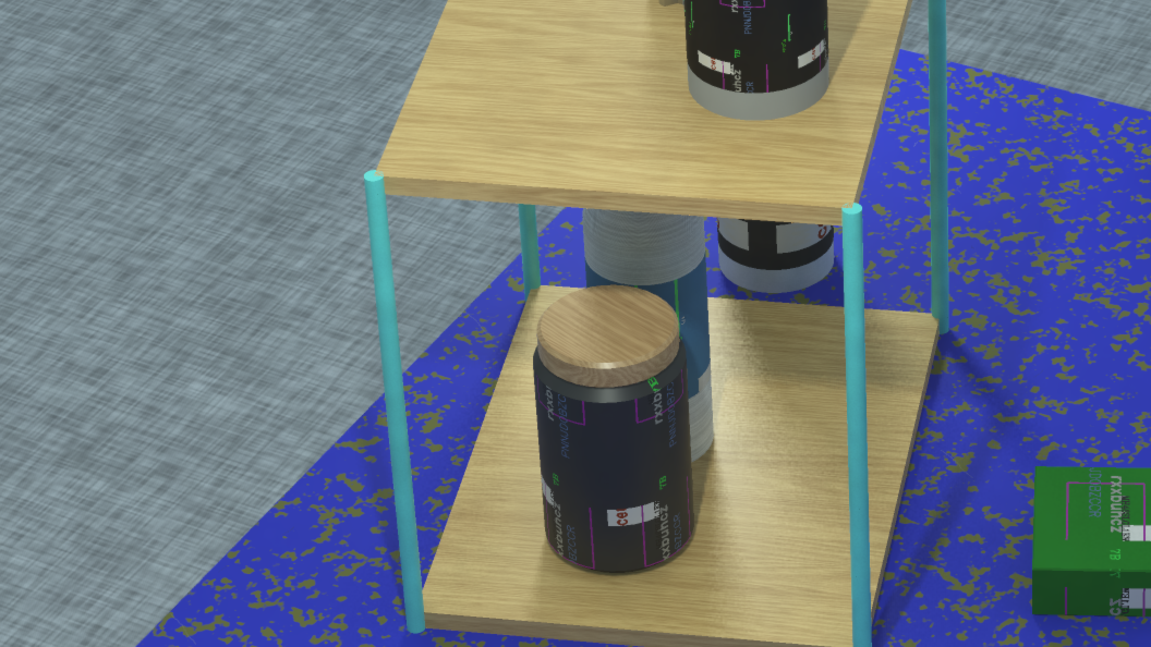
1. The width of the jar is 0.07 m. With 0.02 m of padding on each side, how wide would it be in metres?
0.11
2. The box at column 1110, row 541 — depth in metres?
2.14
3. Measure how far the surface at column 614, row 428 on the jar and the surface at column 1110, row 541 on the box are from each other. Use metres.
0.24
